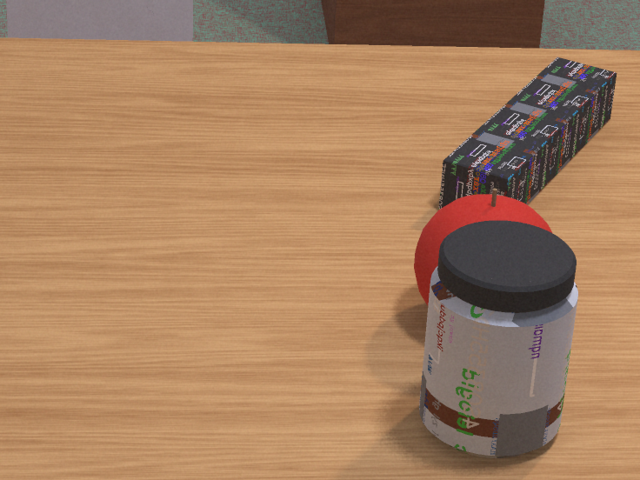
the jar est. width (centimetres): 7
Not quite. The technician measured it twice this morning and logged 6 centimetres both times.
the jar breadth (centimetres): 6
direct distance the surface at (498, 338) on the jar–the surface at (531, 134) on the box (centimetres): 25
